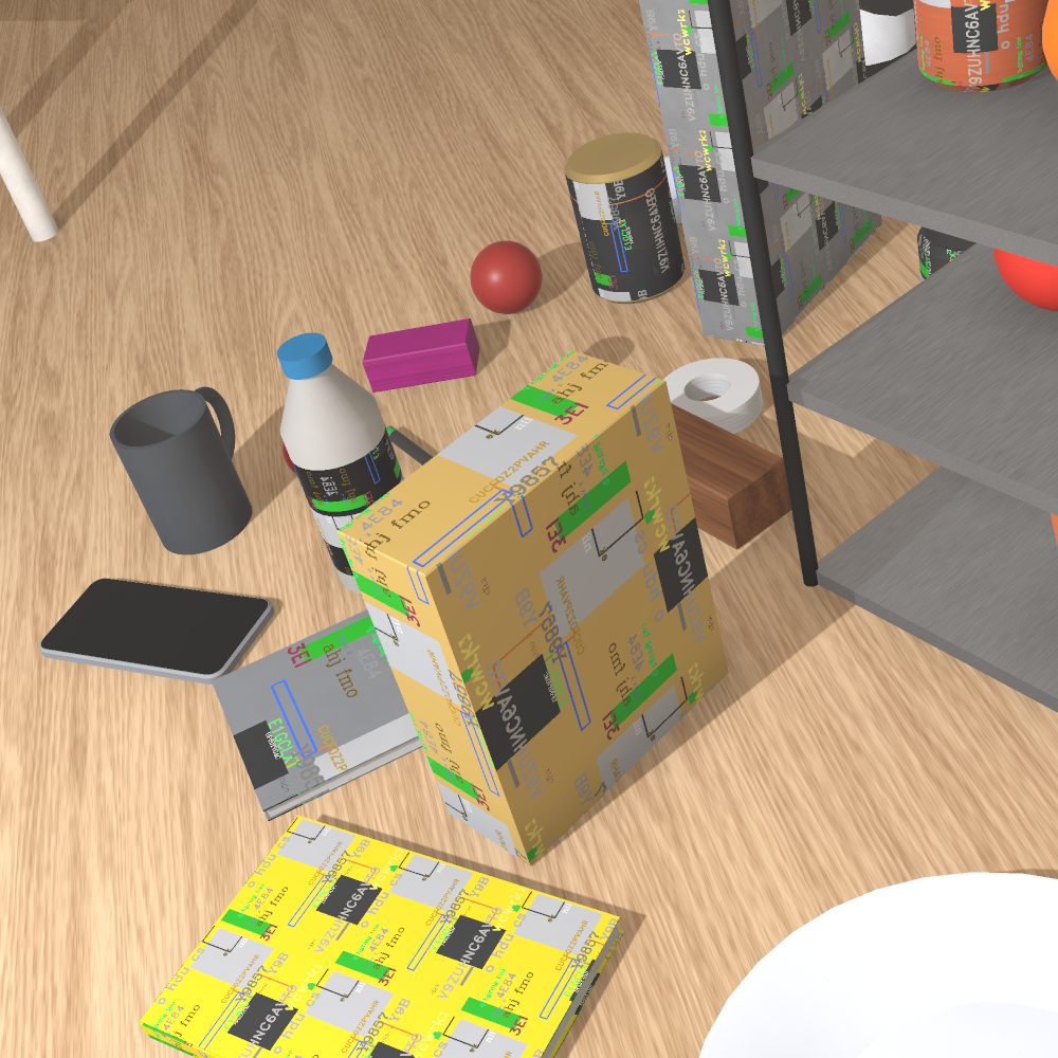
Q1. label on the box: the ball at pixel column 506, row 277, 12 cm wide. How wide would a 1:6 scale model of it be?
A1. 2 cm

